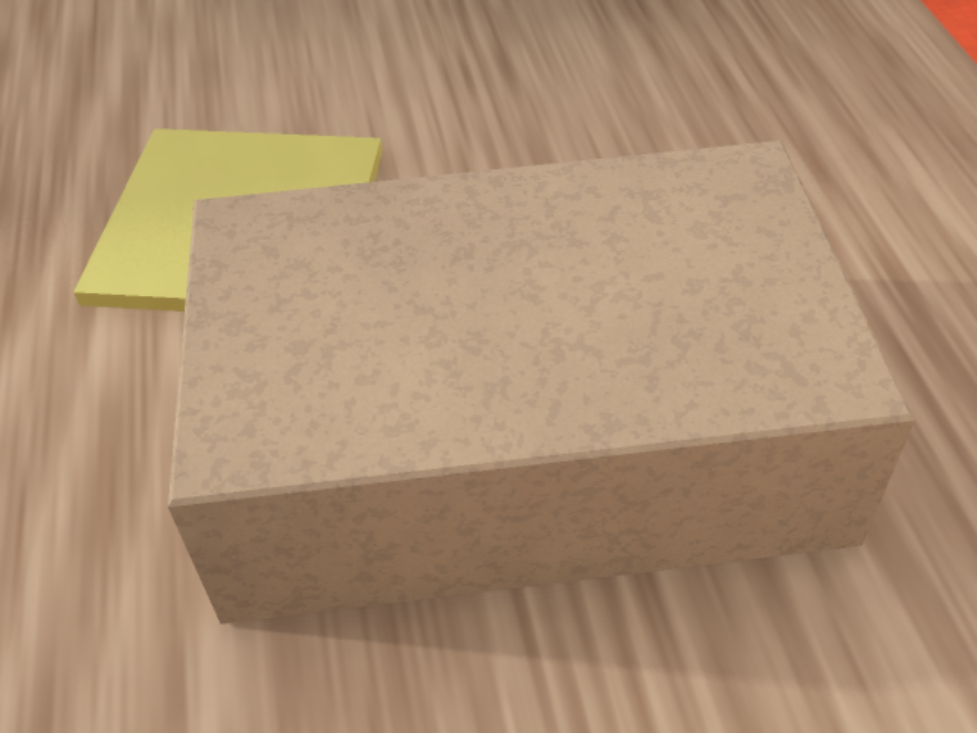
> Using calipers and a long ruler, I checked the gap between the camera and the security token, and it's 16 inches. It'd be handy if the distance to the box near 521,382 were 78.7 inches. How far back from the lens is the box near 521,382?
6.9 inches
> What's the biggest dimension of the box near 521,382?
4.5 inches
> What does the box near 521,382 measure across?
3.1 inches
